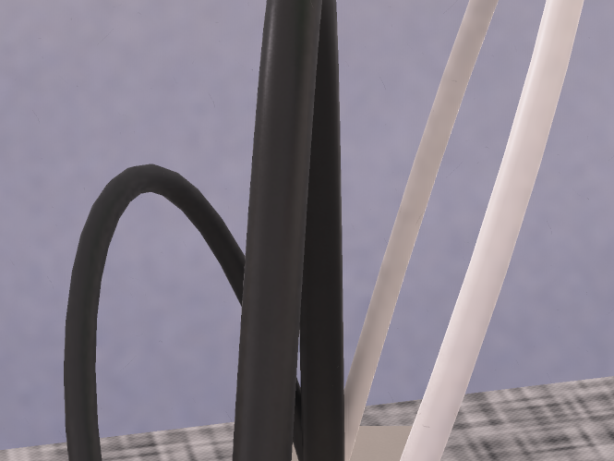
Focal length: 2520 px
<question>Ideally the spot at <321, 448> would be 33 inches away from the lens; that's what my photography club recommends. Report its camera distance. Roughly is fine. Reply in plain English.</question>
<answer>About 30 inches.</answer>
